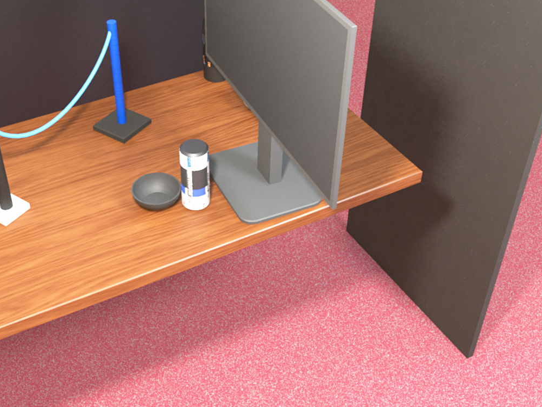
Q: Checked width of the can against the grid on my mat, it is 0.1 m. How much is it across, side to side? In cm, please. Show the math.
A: True span = 10.0 cm (from the question)
So the width is 10.0 cm.
